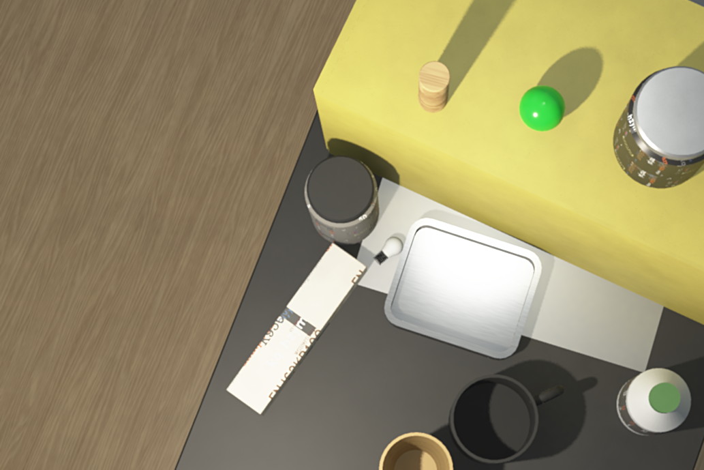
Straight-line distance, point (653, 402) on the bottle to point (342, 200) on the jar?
1.2 feet
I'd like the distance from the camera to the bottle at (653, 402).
5.9 feet
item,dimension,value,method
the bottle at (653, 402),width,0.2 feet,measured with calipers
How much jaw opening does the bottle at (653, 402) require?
0.2 feet
